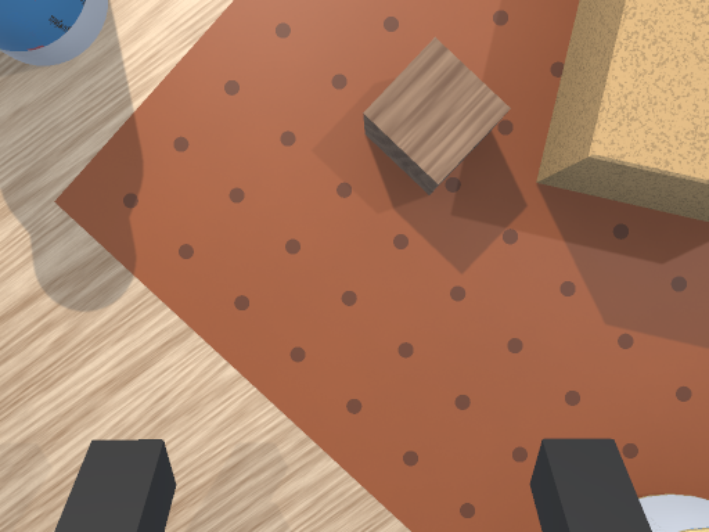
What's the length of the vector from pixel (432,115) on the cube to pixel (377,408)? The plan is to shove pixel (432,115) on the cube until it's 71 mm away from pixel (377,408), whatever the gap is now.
My estimate is 99 mm.

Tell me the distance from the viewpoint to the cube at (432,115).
182 mm from the camera.

